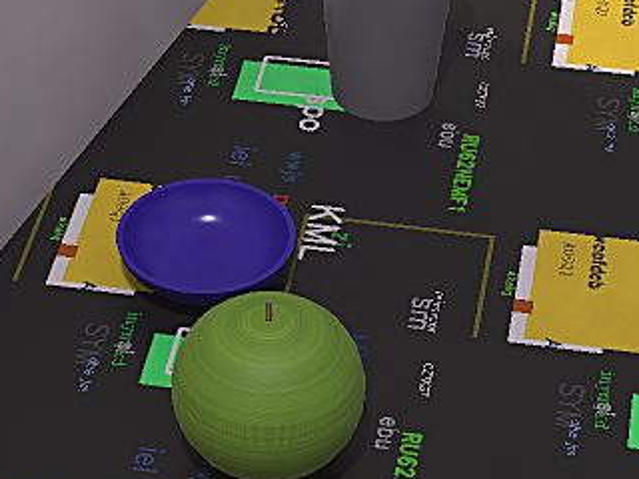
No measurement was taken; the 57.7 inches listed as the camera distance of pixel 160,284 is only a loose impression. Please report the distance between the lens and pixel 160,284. around 42.1 inches
